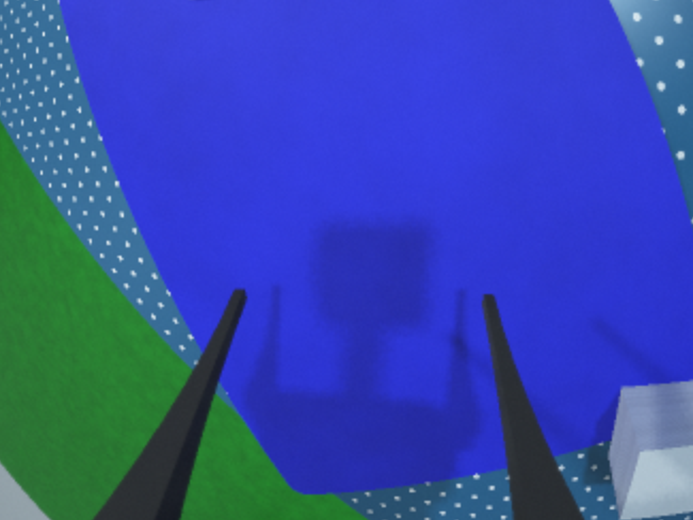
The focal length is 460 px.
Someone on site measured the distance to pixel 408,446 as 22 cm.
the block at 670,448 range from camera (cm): 13.2
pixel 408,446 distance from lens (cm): 22
